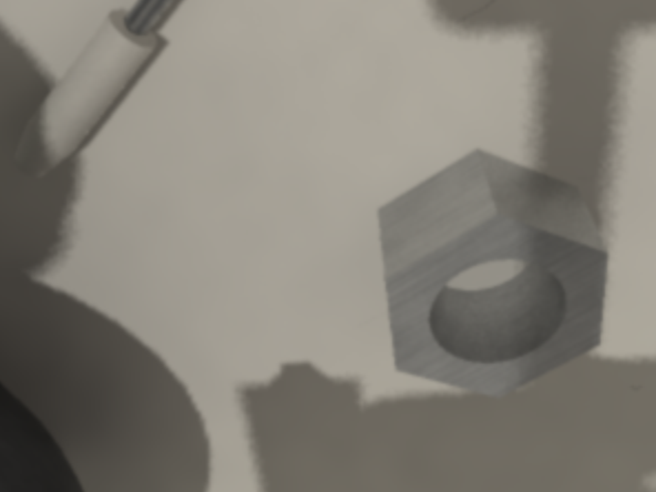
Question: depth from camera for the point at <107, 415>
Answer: Looks like 19.2 cm.

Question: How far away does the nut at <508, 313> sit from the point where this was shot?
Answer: Around 16.6 cm.

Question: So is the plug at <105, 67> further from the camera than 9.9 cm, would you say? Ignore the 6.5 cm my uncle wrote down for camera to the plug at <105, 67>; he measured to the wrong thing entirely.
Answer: yes

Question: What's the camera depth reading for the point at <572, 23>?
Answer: It's 13.7 cm away.

